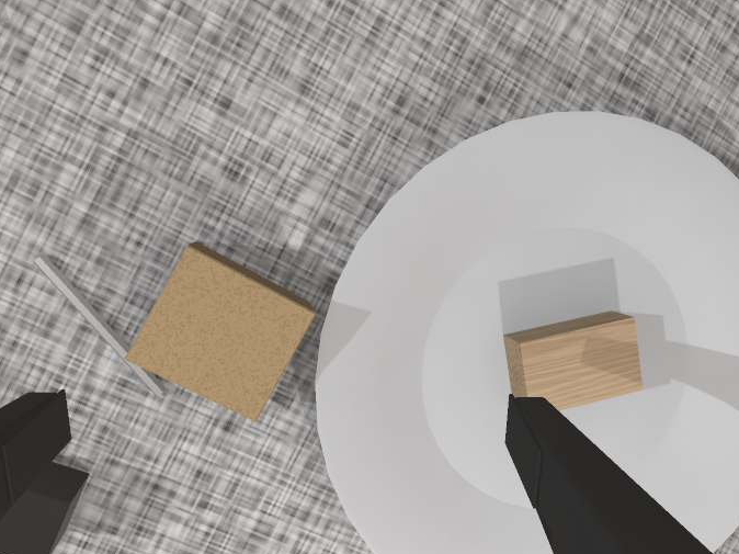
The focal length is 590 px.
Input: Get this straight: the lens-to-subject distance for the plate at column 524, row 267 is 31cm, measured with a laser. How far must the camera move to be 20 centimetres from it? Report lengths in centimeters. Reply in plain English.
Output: It works out to 11 centimetres.
